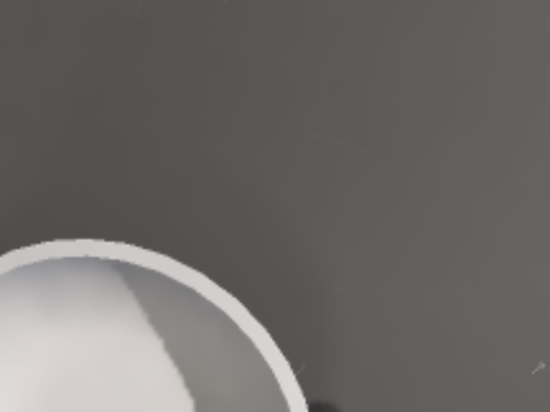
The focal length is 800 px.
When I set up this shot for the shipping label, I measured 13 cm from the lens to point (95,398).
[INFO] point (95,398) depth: 13 cm
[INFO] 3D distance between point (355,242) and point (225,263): 2 cm
